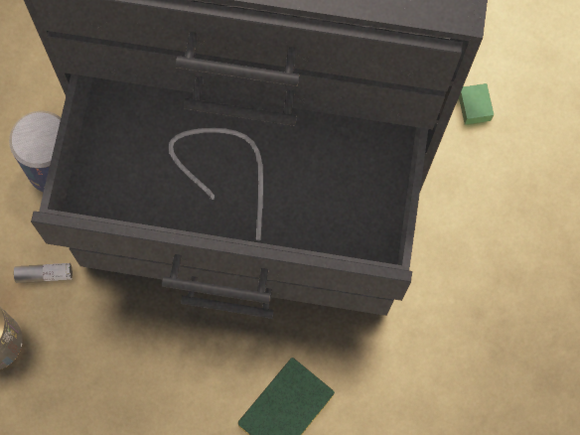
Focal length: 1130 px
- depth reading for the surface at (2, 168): 57.8 in
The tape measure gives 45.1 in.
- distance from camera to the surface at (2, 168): 45.1 in
